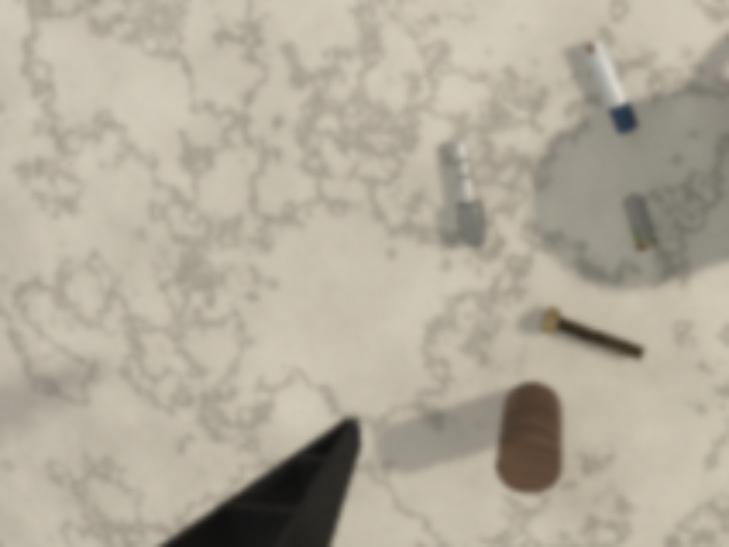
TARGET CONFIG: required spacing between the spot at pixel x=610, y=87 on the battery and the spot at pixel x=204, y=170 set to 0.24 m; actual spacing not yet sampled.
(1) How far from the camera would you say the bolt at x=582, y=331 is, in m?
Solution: The camera is 0.364m from the bolt at x=582, y=331.
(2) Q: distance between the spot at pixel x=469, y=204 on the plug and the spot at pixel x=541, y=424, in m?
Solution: Around 0.107m, point to point.
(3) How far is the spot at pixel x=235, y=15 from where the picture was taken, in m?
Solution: Somewhere near 0.369m.
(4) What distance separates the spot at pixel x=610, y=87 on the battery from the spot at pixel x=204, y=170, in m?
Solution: I get 0.206m.
